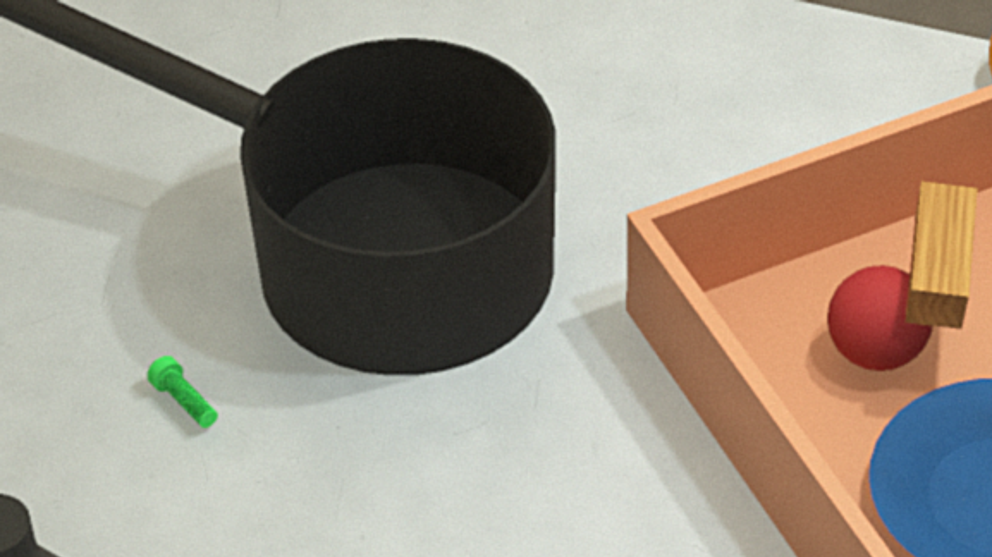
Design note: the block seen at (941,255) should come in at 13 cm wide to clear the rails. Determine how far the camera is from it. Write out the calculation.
True size ≈ 3.0 cm
Edge pixels: (911, 252), (969, 258)
Size in the image = √((969 − 911)² + (258 − 252)²) = 58 px
Focal length ≈ 2900 px
Depth = focal length × true size ÷ size in the image = 2900 × 3.0 ÷ 58 = 150.0 cm
